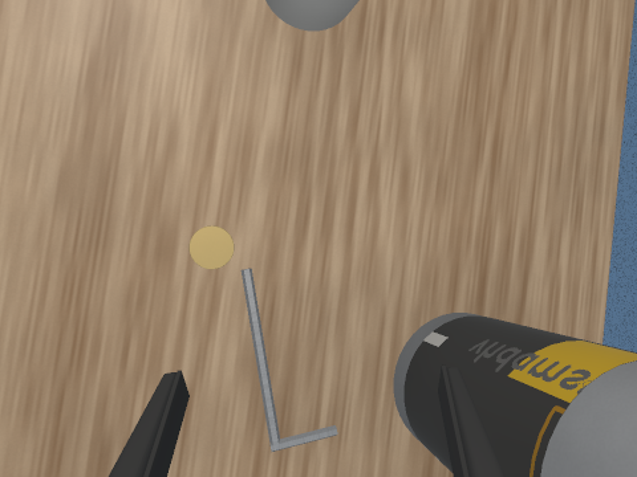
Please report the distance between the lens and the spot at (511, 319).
256 millimetres.
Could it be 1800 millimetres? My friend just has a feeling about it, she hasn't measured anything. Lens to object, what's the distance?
256 millimetres.
